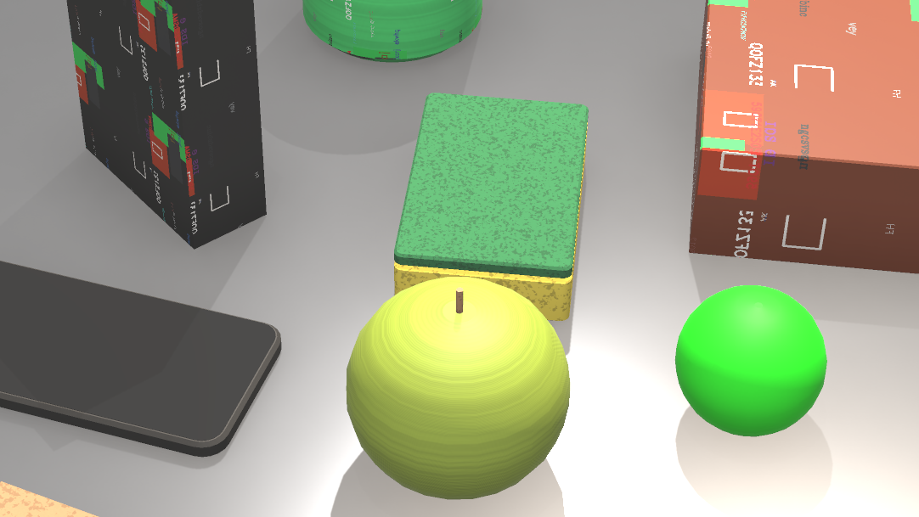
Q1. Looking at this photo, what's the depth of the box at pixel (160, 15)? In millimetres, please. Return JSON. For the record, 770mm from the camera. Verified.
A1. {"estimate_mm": 770}

